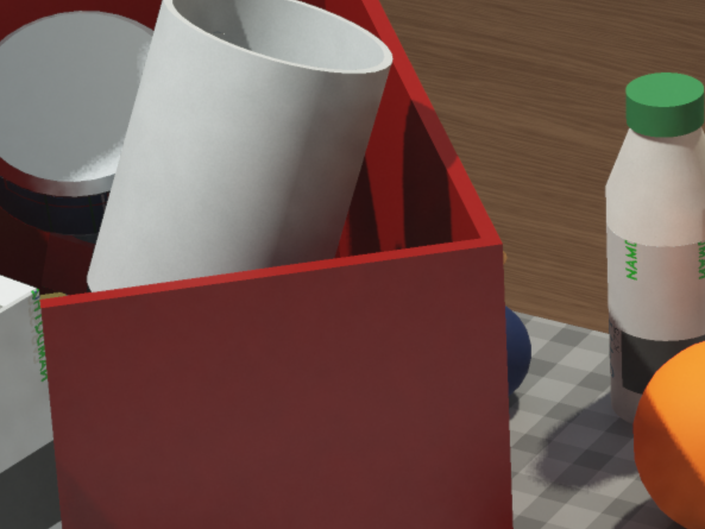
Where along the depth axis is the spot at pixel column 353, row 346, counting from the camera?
145 cm
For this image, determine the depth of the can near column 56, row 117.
158 cm
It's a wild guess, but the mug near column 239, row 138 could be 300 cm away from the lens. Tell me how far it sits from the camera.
145 cm
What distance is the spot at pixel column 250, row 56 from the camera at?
144 cm
